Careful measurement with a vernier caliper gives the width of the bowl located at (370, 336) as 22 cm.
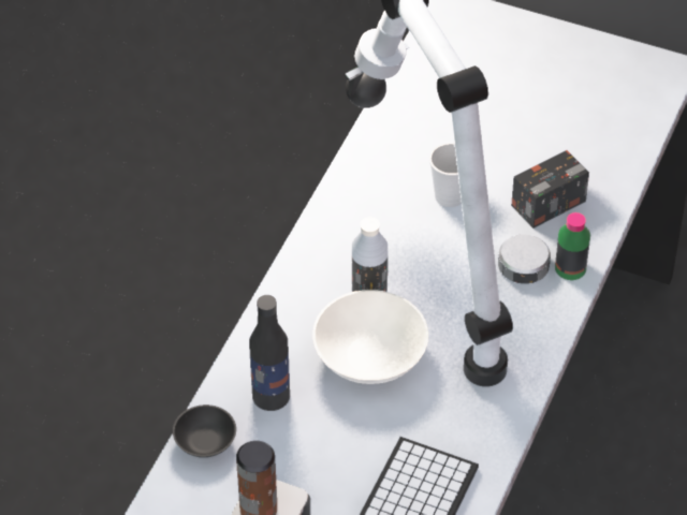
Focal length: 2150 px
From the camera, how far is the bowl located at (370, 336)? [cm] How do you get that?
Real span = 22.0 cm (your figure)
Opposite edges: (313, 336), (427, 336)
Span in pixels = 427 - 313 = 114 px
Depth = focal length × real span / span in pixels = 2150 × 22.0 / 114 = 414.9 cm
